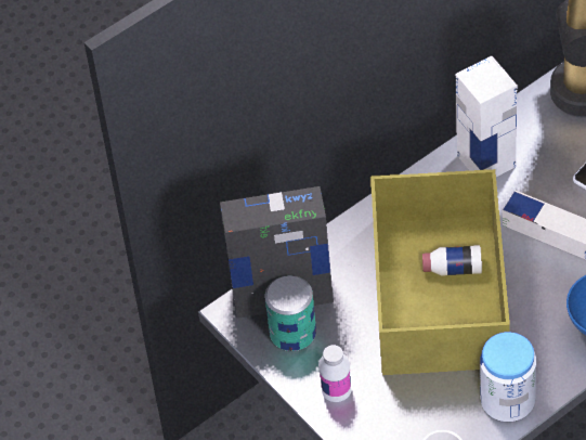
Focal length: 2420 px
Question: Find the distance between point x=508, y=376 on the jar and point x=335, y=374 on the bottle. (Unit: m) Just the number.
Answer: 0.27

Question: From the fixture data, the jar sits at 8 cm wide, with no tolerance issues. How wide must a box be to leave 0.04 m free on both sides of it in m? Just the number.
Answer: 0.16

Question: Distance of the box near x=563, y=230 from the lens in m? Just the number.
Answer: 3.75

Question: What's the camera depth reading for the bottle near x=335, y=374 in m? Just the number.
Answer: 3.56

